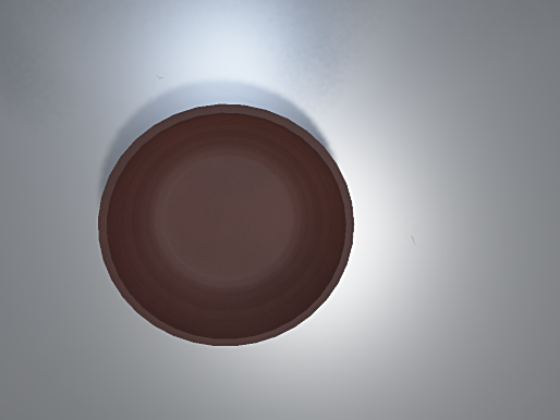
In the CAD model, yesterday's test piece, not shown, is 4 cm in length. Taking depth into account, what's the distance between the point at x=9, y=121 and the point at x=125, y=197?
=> 5 cm
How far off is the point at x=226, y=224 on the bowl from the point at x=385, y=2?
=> 10 cm
